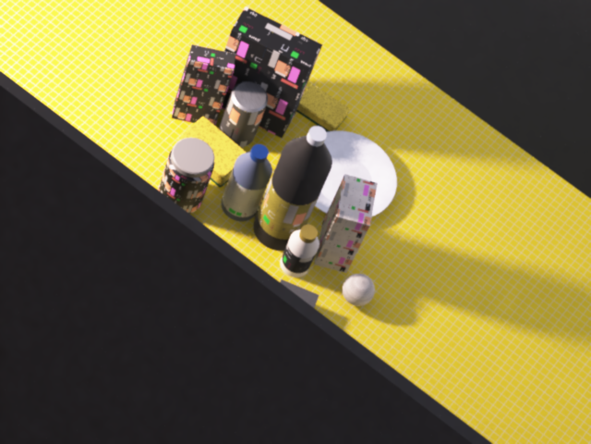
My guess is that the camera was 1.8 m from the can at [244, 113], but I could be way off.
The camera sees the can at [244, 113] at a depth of 3.56 m.
